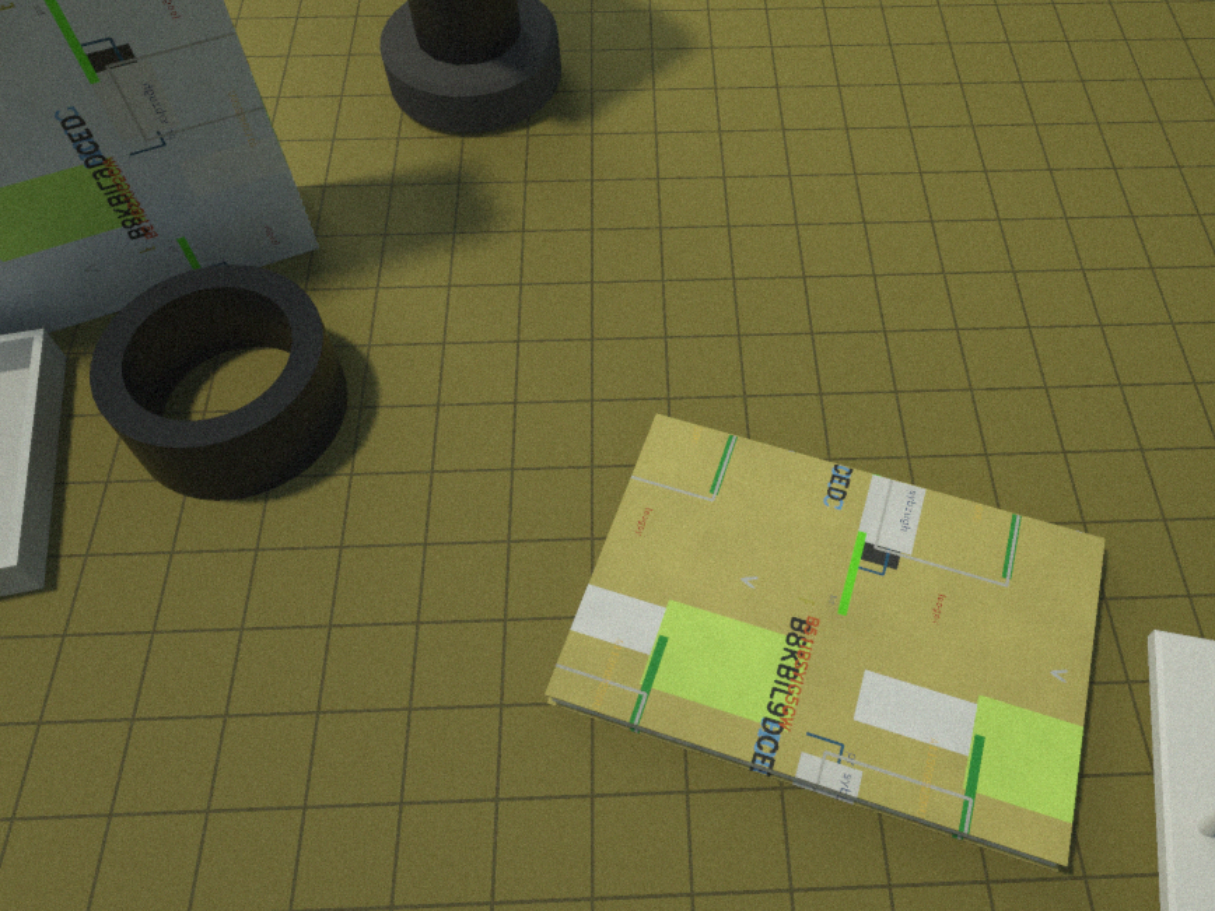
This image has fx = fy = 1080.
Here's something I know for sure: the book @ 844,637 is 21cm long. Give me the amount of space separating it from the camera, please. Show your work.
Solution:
True size = 21.0 cm (from the question)
Edges: (603, 547), (1086, 707)
Size in pixels = sqrt((1086 - 603)**2 + (707 - 547)**2) = 509 px
Distance = focal length * true size / size in pixels = 1080 * 21.0 / 509 = 44.6 cm
